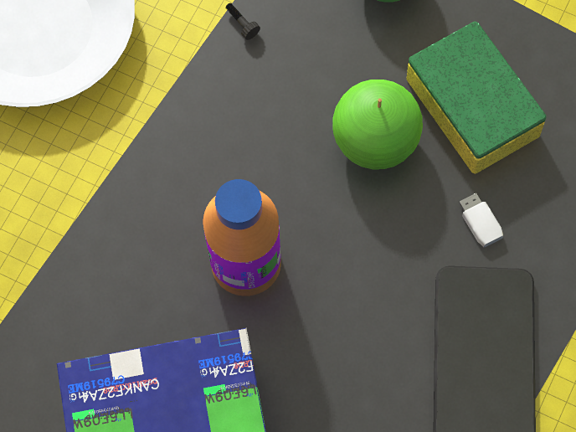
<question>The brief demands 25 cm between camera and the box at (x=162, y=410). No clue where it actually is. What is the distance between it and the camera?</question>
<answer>about 95 cm</answer>
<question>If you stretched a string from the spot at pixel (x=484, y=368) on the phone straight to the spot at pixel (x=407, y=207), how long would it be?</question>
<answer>about 13.3 cm</answer>
